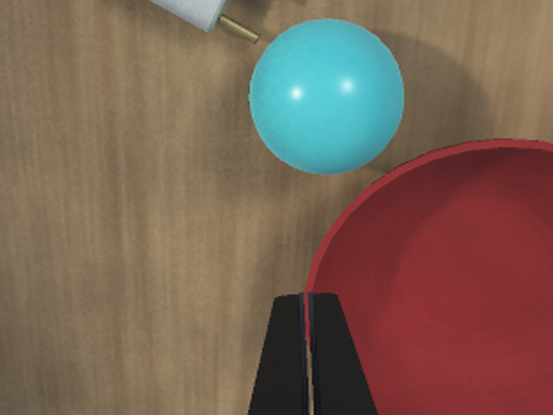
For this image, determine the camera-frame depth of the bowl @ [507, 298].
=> Approx. 0.303 m.
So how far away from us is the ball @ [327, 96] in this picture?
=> Approx. 0.219 m.
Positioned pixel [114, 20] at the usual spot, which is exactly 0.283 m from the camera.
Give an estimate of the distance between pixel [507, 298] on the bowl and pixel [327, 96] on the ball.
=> Approx. 0.149 m.
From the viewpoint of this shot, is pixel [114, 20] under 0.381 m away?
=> Yes.
